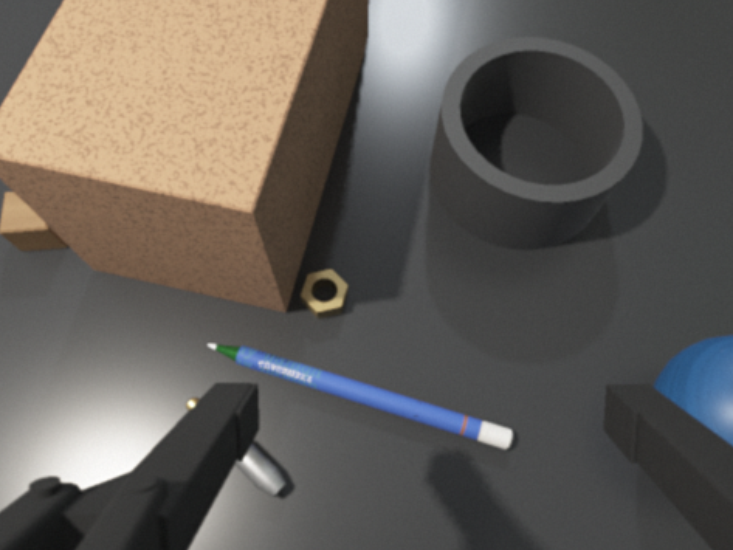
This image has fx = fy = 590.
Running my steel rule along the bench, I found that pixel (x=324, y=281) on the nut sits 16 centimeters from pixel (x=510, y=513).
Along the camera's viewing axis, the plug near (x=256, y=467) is 30 centimeters out.
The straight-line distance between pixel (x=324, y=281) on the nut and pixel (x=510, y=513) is 16 centimeters.
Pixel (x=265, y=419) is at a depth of 32 centimeters.
